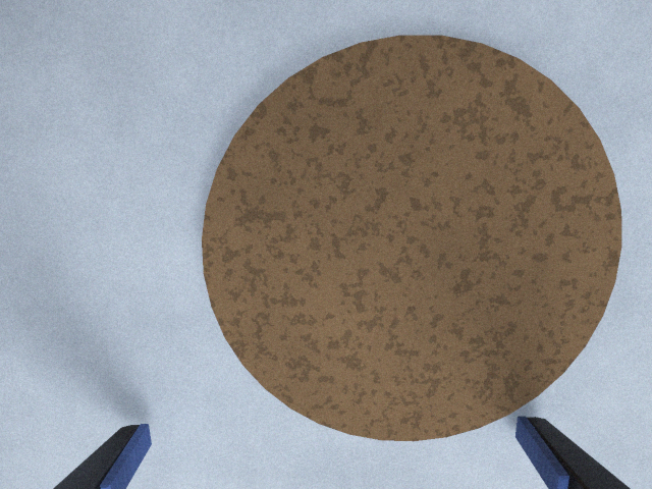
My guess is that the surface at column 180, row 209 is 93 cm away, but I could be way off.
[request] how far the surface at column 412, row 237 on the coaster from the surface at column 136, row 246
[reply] 7 cm.
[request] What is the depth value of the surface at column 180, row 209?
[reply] 10 cm.
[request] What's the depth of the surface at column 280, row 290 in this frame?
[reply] 10 cm.
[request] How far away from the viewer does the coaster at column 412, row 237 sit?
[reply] 10 cm.
